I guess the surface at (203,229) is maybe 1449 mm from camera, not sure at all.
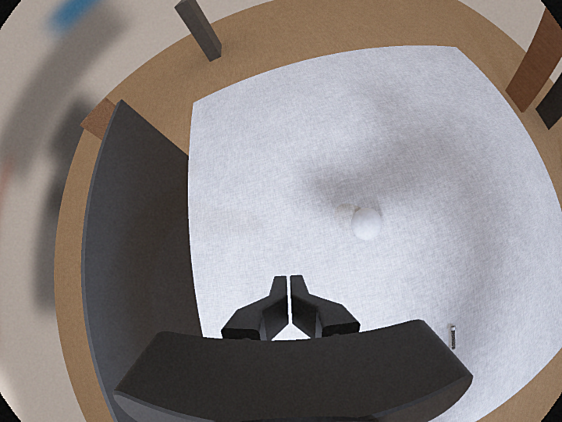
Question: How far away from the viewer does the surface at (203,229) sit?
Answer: approx. 322 mm

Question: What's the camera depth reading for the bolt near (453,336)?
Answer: approx. 175 mm

